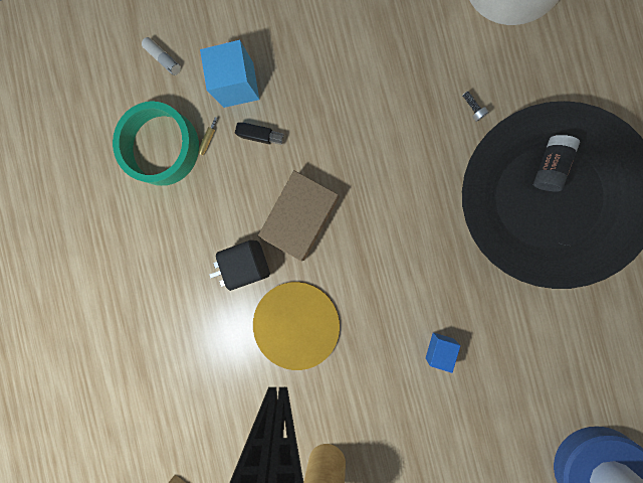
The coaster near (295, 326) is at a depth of 377 millimeters.
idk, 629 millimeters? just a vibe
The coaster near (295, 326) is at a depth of 377 millimeters.
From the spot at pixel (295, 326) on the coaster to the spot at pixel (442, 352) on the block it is 159 millimeters.
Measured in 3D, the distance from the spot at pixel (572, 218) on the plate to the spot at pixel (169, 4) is 521 millimeters.
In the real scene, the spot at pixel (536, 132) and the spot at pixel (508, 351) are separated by 234 millimeters, point to point.
